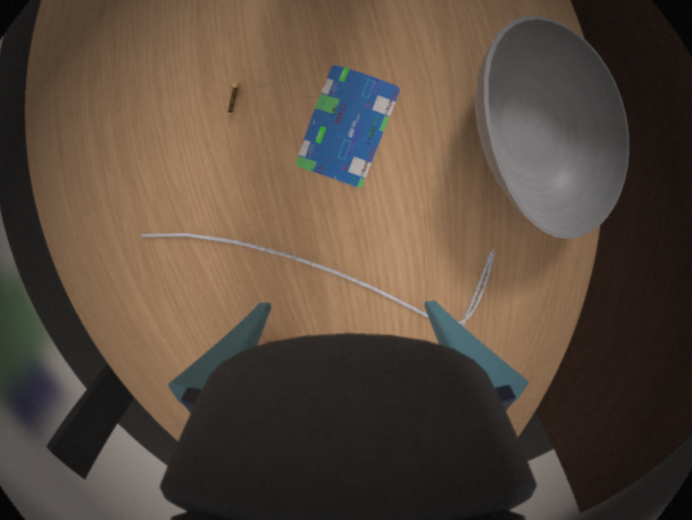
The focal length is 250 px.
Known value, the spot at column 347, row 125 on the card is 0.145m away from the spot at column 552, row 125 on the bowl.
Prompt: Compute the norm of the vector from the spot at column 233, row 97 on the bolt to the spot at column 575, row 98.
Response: ~0.226m

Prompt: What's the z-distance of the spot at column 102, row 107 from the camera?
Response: ~0.113m

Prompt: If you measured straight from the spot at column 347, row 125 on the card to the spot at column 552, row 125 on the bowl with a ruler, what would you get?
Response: 0.145m

